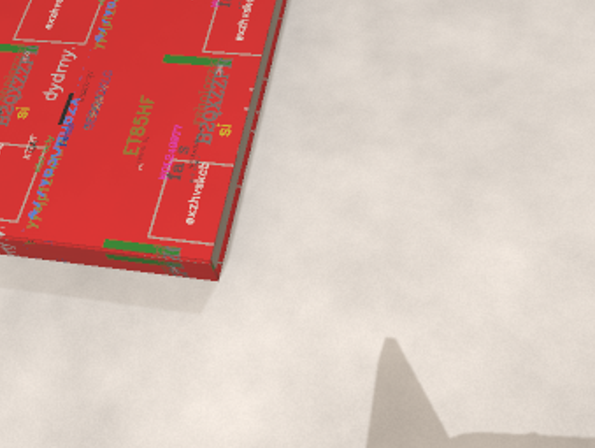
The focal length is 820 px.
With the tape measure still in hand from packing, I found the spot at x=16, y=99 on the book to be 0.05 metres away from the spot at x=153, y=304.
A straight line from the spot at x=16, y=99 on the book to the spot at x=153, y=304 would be 0.05 metres long.
